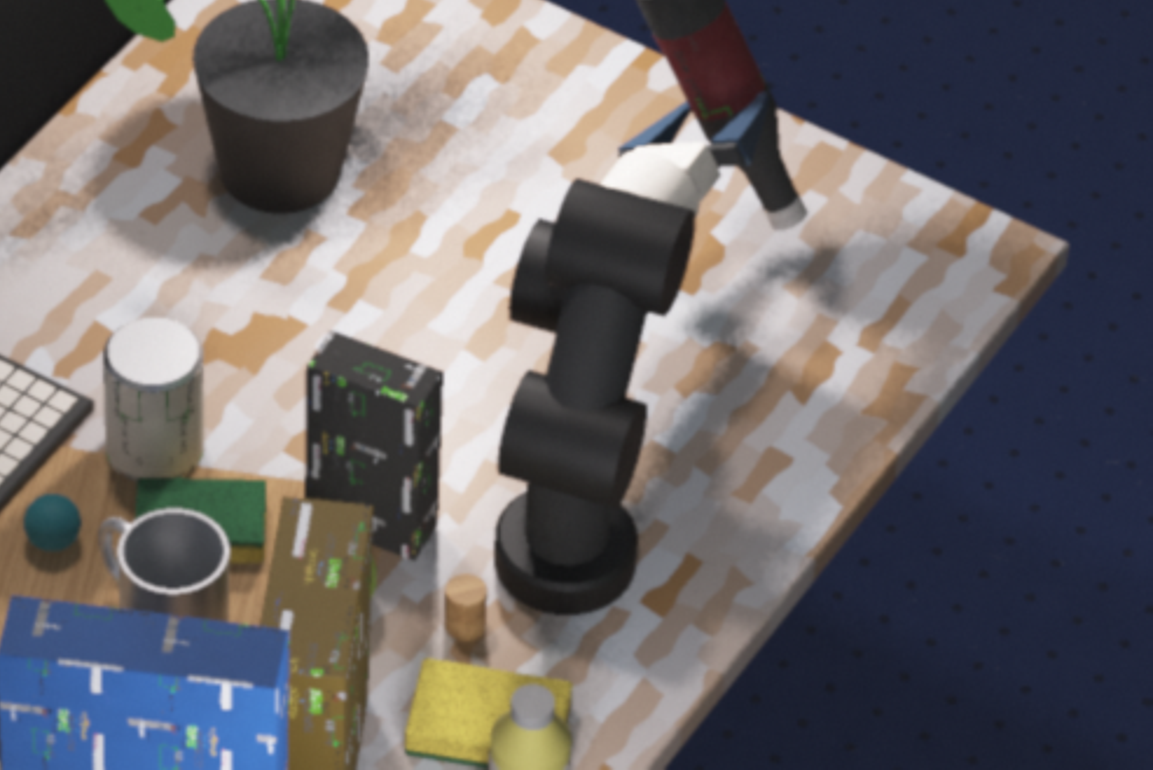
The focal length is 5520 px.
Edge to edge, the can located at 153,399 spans 0.07 m.
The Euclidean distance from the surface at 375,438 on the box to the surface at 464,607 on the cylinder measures 0.14 m.
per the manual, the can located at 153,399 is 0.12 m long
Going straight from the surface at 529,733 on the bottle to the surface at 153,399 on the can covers 0.42 m.
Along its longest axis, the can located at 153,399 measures 0.12 m.
